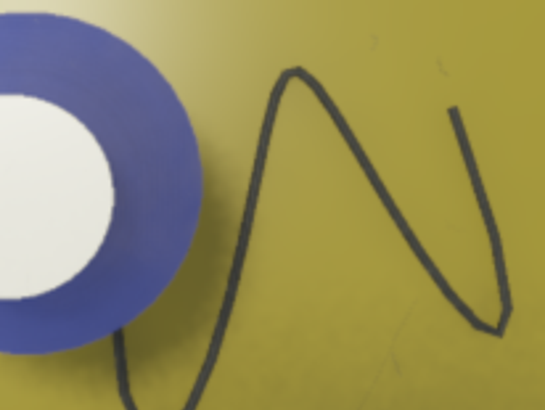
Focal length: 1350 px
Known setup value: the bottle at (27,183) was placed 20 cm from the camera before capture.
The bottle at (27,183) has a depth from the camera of 20 cm.
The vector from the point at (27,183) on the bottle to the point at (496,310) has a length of 21.1 cm.
